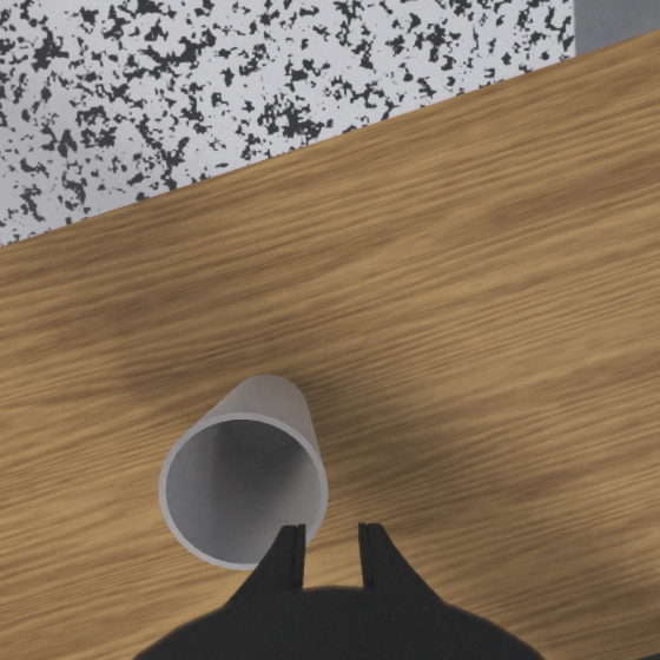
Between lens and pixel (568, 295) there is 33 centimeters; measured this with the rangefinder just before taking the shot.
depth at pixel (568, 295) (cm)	33
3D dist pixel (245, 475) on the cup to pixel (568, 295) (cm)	21
